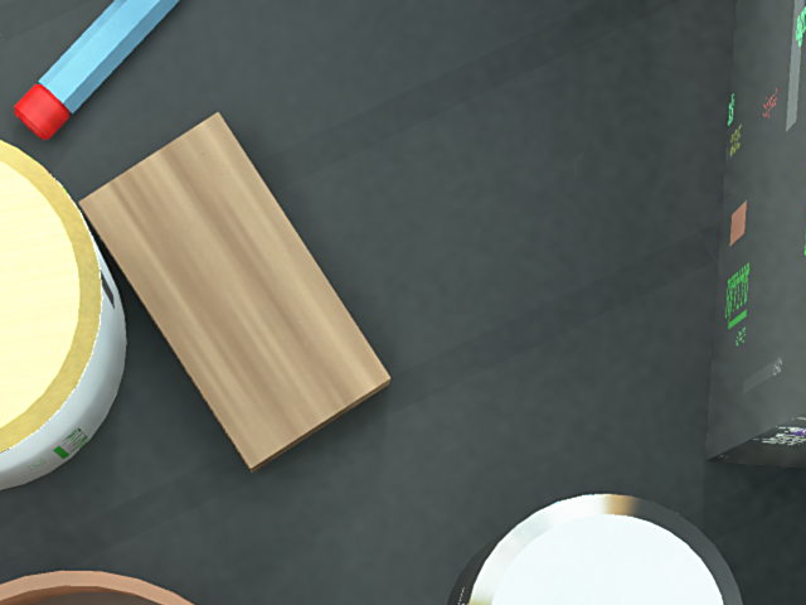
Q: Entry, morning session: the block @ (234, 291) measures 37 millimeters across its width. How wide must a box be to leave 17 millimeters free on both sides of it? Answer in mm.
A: 71 millimeters
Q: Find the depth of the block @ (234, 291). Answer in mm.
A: 927 millimeters
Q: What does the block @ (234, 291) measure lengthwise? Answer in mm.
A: 71 millimeters
